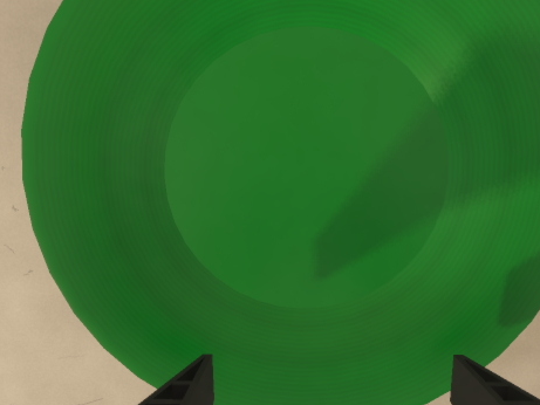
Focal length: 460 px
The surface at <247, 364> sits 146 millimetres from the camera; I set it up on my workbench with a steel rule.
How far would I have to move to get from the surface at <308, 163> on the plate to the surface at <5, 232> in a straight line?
Around 102 millimetres
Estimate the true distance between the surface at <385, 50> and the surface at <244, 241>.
Around 72 millimetres
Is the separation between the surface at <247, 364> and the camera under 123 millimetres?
No
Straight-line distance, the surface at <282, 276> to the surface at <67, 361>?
Around 83 millimetres
